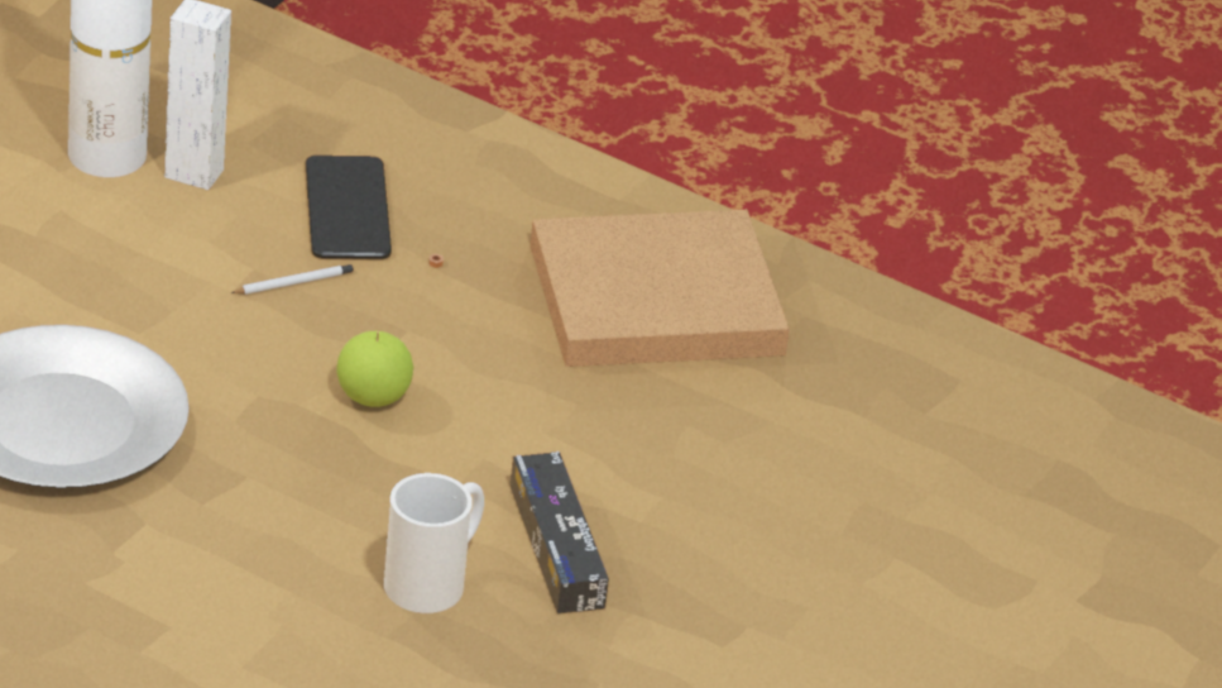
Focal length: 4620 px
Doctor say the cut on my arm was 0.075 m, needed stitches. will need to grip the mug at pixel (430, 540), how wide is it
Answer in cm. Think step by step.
Depth ≈ 399.3 cm
Opposite edges: (388, 533), (465, 552)
Apparent size = √((465 - 388)² + (552 - 533)²) = 79 px
True size = depth · apparent size / focal length = 399.3 · 79 / 4620 = 6.8 cm
